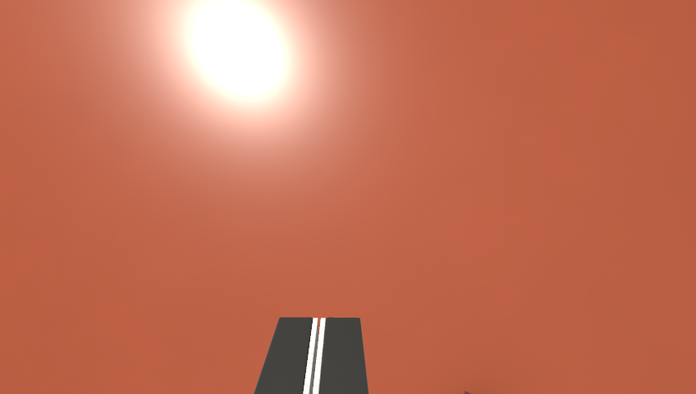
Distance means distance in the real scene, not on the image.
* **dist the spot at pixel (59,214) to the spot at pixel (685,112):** 32 centimeters
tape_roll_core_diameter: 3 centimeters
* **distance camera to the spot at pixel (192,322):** 23 centimeters
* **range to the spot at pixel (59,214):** 25 centimeters
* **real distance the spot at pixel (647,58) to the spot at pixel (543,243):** 10 centimeters
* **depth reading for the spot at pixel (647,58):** 21 centimeters
